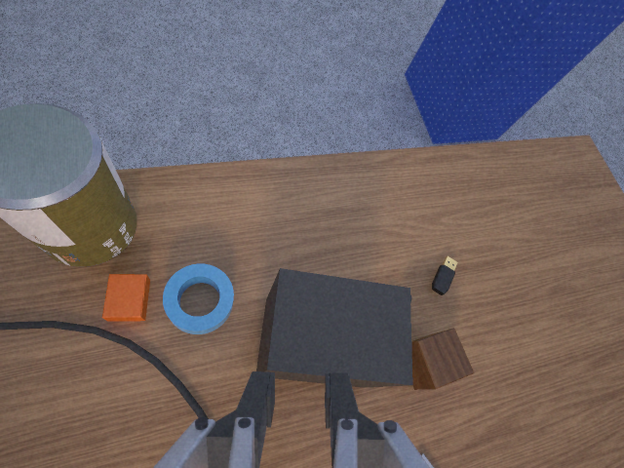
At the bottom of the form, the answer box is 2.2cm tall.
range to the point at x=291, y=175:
37.5cm
